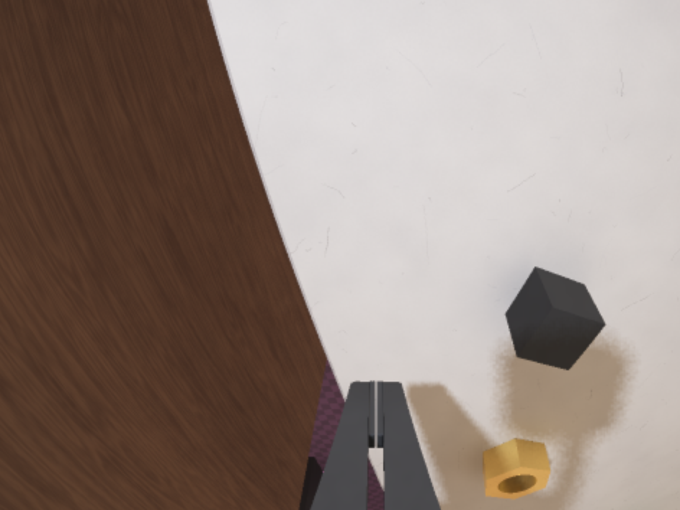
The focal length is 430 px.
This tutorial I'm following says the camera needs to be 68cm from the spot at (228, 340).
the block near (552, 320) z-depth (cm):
14
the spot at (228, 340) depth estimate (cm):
50
